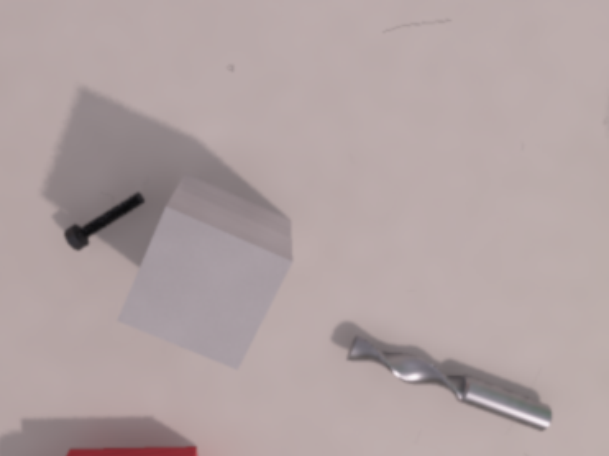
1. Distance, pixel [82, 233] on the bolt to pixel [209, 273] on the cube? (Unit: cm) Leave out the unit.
6.3
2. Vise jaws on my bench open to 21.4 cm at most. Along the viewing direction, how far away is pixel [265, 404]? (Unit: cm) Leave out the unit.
27.4
